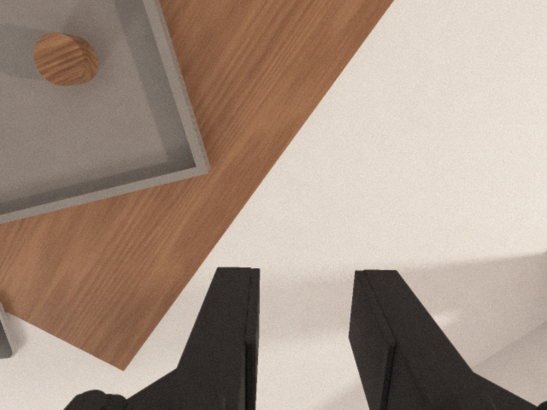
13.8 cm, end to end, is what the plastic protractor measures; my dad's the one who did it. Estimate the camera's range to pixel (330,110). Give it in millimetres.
Approx. 333 millimetres

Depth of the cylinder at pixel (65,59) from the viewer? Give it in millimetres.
Approx. 290 millimetres

